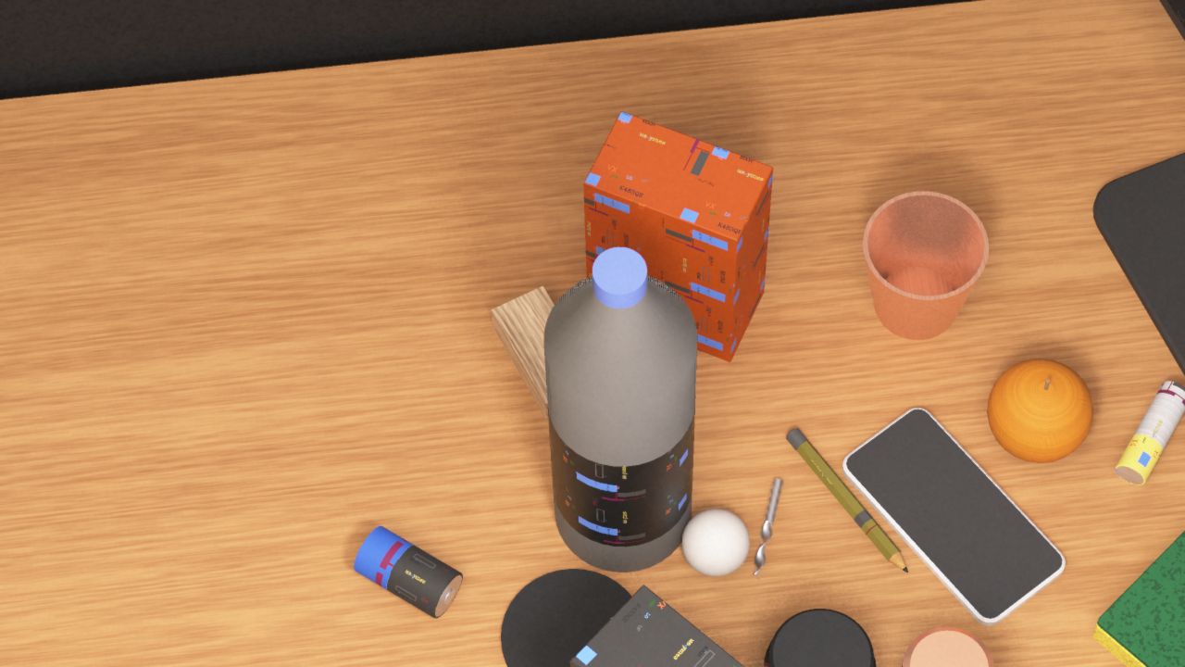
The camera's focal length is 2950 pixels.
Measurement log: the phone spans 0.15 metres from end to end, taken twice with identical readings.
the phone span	0.15 metres
